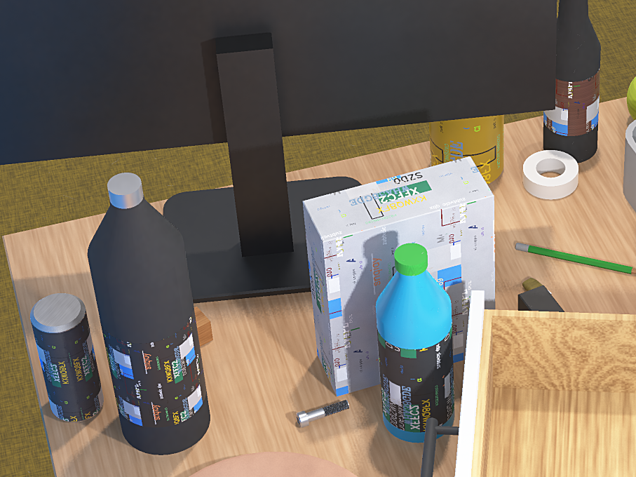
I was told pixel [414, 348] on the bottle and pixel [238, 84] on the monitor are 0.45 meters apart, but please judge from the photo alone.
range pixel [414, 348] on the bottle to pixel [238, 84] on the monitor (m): 0.33
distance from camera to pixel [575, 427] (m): 1.94
